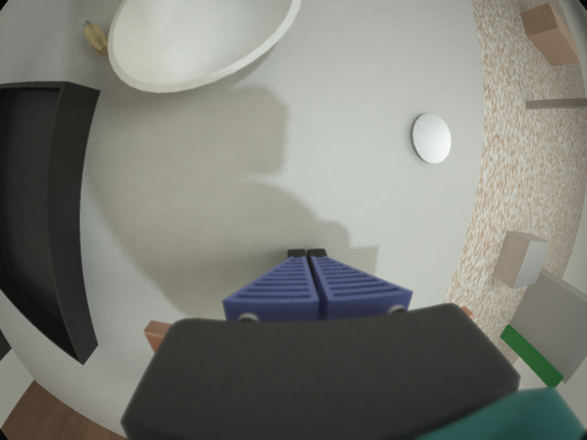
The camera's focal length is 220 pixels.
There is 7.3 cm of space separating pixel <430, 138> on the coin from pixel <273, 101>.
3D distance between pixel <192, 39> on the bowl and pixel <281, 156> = 6.7 cm
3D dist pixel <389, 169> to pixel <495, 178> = 155.5 cm
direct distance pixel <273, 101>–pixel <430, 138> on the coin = 7.3 cm
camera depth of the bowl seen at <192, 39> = 6.6 cm
